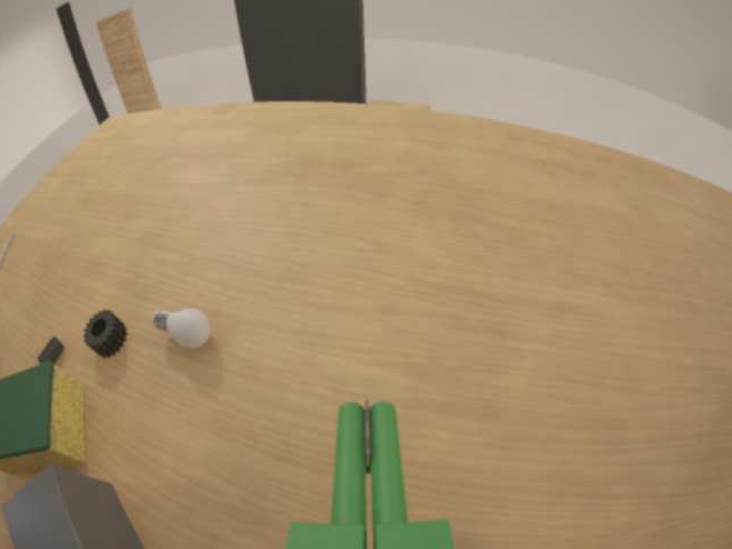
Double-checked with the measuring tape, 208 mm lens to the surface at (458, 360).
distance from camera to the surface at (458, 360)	208 mm
